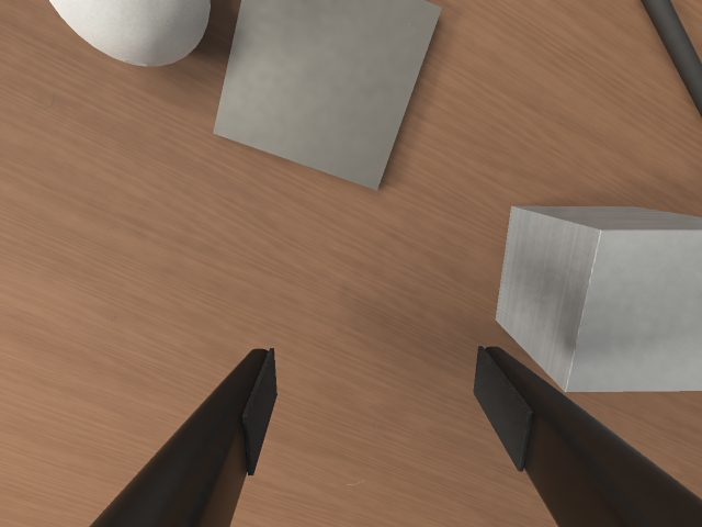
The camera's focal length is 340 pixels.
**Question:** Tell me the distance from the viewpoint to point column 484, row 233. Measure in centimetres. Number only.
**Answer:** 17.7

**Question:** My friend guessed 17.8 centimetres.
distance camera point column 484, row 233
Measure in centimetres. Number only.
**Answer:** 17.7

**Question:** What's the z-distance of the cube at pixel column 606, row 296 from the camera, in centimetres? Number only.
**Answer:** 12

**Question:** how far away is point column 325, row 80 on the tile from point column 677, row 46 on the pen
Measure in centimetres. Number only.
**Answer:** 15.3

